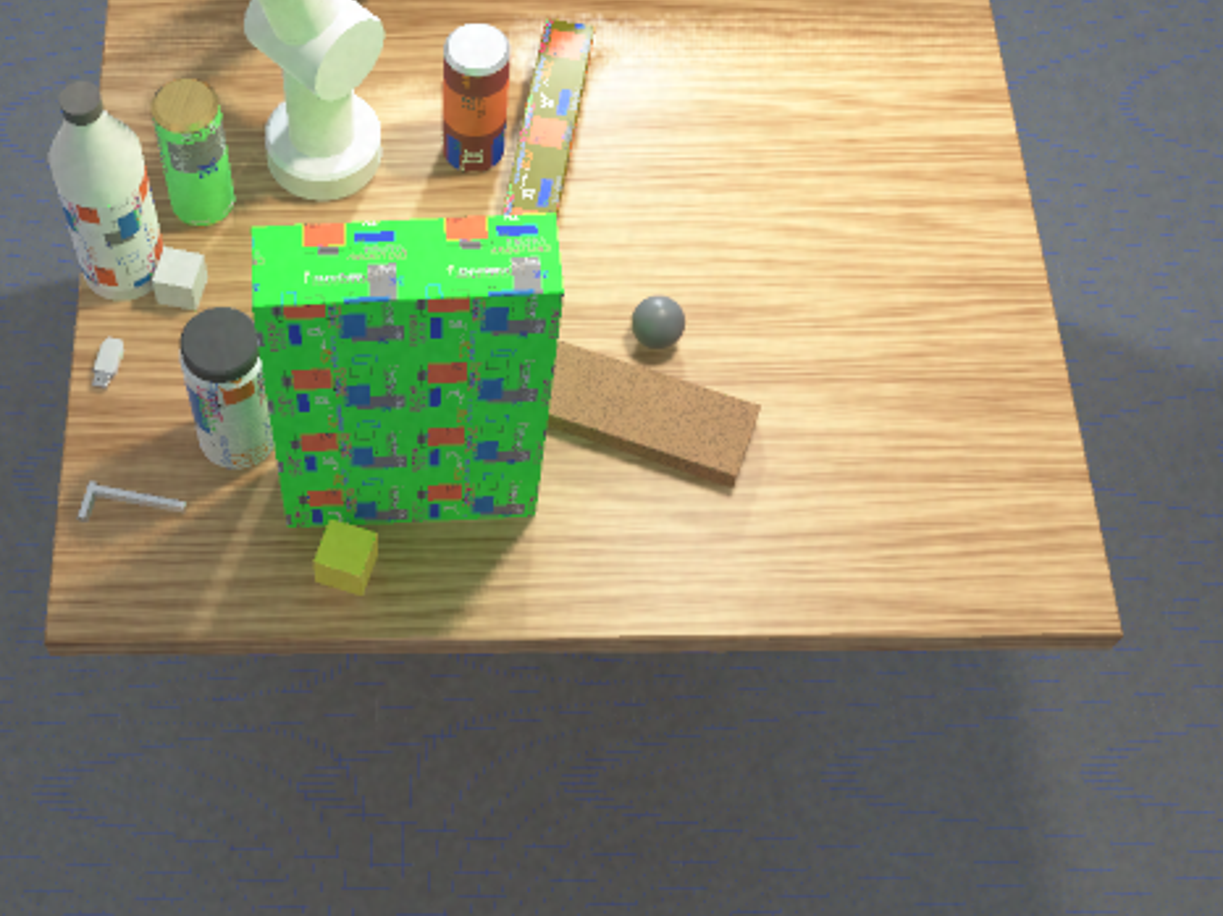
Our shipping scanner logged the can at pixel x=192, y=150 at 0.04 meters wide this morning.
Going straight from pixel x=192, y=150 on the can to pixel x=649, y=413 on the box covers 0.32 meters.
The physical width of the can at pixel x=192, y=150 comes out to 0.04 meters.
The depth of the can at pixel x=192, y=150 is 1.07 meters.
